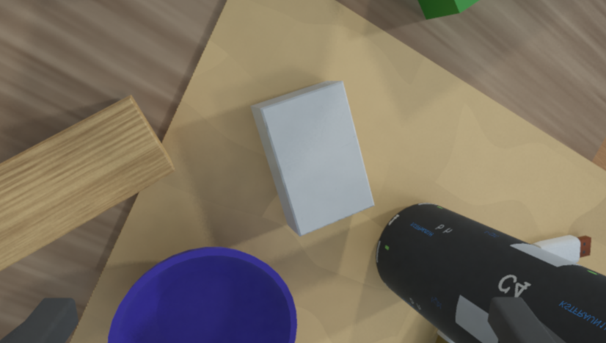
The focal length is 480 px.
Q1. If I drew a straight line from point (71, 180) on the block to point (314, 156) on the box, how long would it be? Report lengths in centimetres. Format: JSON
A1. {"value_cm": 9.8}

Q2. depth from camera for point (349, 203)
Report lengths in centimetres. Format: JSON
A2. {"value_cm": 22.3}

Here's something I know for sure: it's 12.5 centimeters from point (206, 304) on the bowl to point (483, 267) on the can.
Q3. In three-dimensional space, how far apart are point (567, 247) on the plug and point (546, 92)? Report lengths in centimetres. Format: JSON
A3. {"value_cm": 9.3}

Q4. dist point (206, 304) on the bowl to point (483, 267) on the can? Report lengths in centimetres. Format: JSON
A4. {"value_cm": 12.5}

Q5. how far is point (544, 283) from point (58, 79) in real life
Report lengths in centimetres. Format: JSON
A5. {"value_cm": 19.9}

